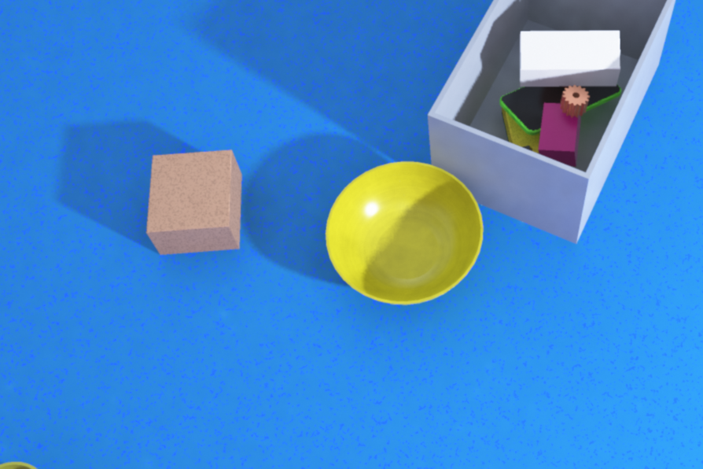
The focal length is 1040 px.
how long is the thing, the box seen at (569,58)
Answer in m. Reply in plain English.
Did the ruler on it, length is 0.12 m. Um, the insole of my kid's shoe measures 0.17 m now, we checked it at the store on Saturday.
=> The true length of the box seen at (569,58), not its pixel size, is 0.12 m.
